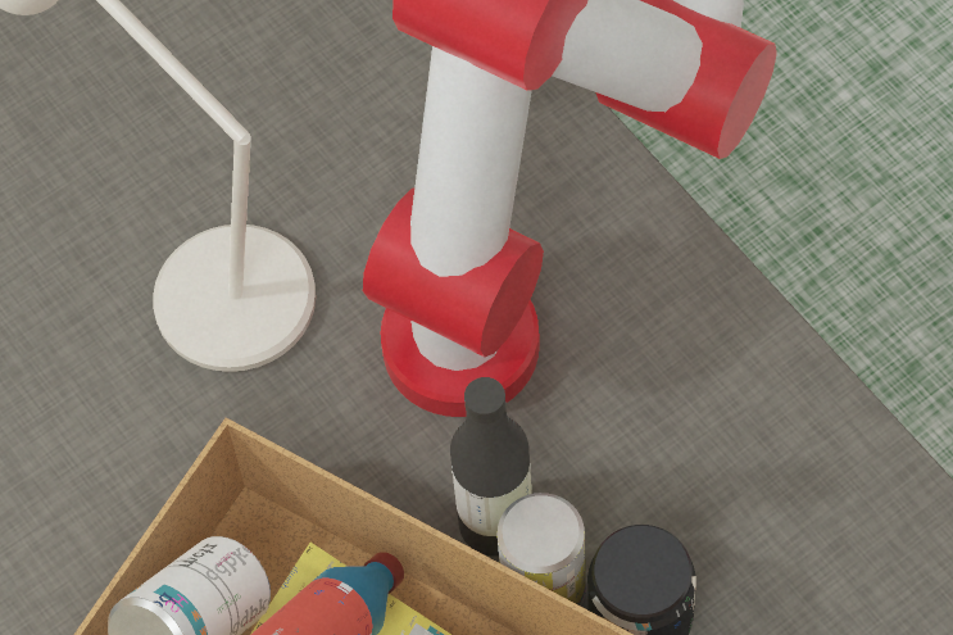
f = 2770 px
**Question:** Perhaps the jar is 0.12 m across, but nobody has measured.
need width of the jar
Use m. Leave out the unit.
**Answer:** 0.09

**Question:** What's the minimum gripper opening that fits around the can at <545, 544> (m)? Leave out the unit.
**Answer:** 0.07

